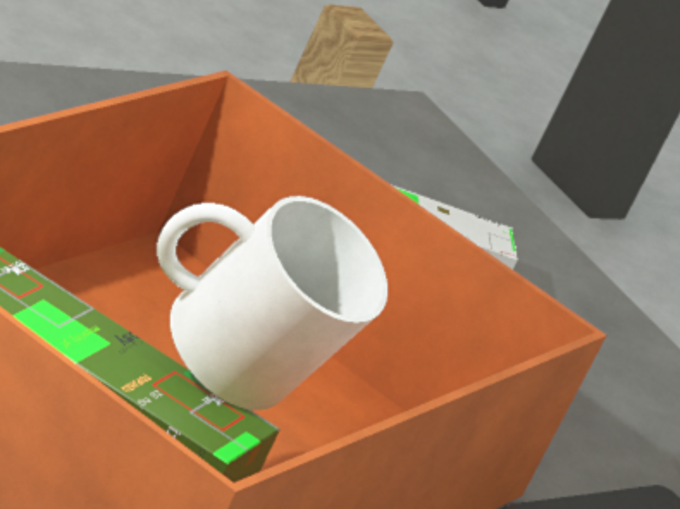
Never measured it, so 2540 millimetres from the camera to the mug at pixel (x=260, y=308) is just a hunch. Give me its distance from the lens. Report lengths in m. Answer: 1.88
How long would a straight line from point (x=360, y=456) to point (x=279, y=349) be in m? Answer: 0.07
